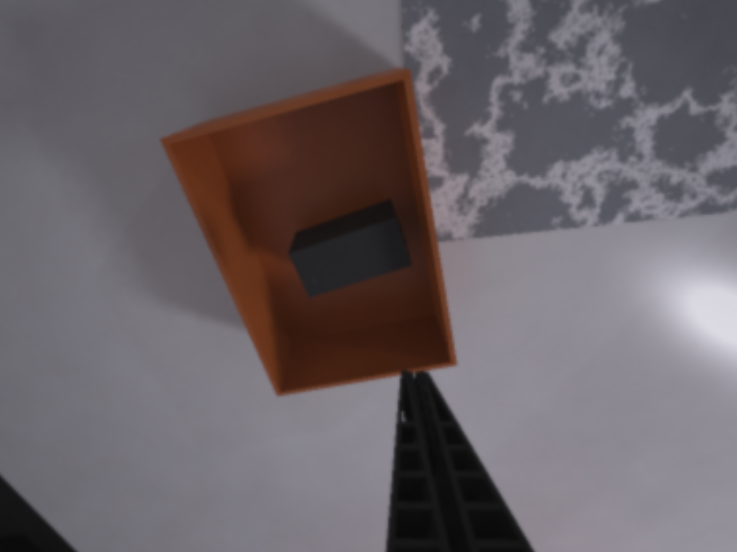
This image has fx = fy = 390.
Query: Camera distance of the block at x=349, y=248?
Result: ~201 mm.
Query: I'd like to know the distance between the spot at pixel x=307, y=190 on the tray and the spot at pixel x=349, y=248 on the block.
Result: ~44 mm.
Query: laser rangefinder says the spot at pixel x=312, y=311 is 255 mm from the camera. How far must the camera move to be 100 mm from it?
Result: 155 mm.
